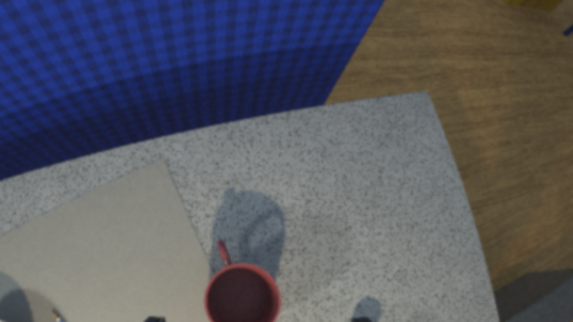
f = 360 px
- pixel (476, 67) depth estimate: 74.2 inches
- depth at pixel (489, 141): 68 inches
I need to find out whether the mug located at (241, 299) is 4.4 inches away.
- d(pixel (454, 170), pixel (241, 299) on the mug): 16.9 inches
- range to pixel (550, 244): 63.3 inches
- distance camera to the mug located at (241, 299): 18.4 inches
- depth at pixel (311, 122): 22.8 inches
